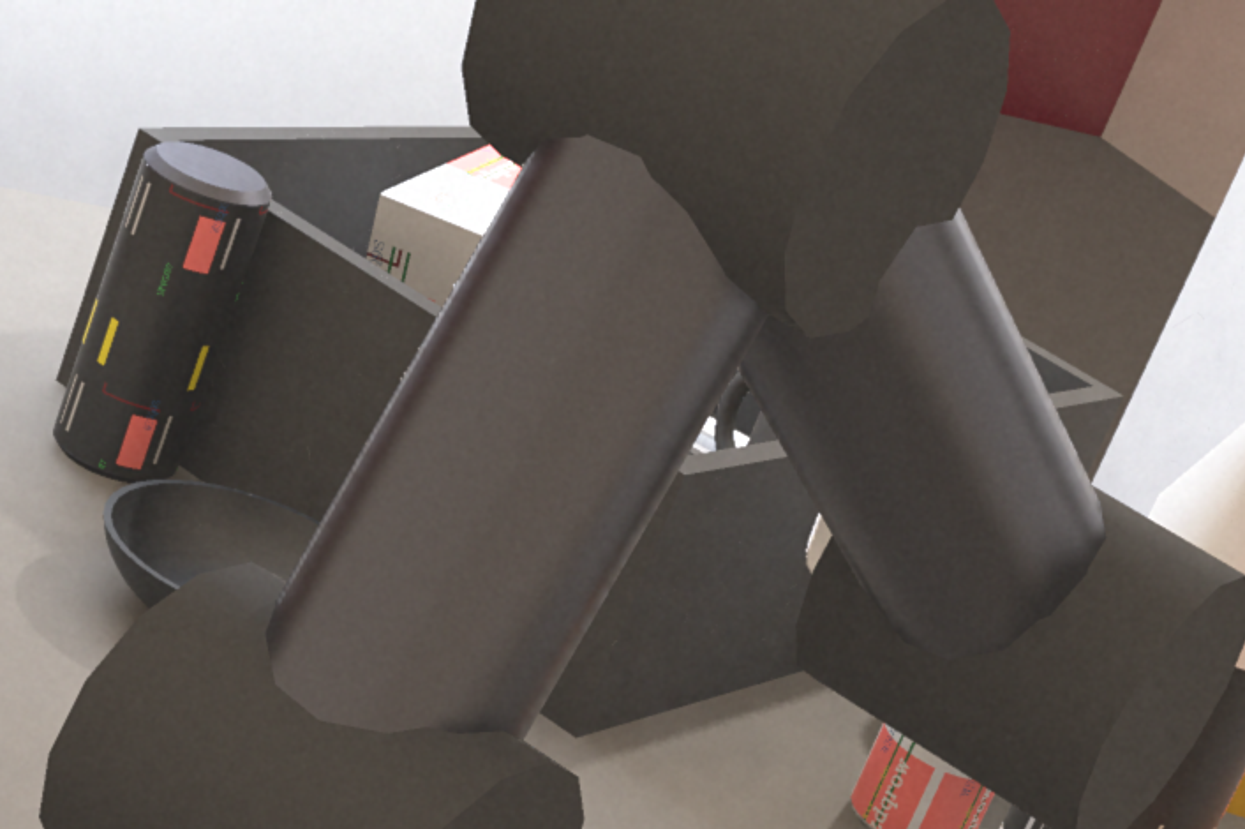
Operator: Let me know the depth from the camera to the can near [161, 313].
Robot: Maybe 127 centimetres.
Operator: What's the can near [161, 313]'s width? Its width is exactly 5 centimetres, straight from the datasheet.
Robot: Based on your figure, 5 centimetres.
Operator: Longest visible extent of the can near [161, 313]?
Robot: 13 centimetres.
